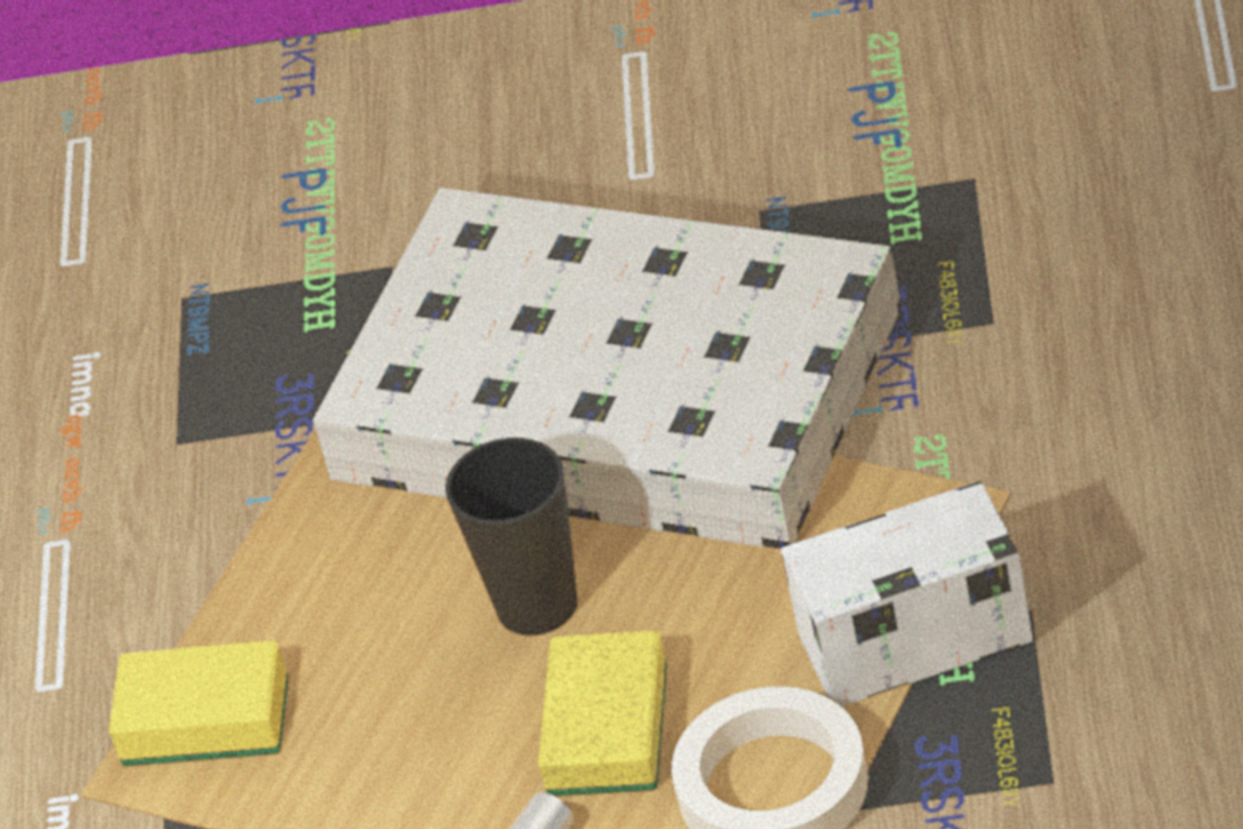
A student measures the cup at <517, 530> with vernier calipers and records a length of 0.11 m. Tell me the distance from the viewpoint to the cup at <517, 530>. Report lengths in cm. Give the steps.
Actual size ≈ 11.0 cm (your figure)
Edges: (489, 442), (562, 625)
Size in the image = √((562 - 489)² + (625 - 442)²) = 197 px
Focal length ≈ 4910 px
Depth = focal length · actual size / size in the image = 4910 · 11.0 / 197 = 274.2 cm
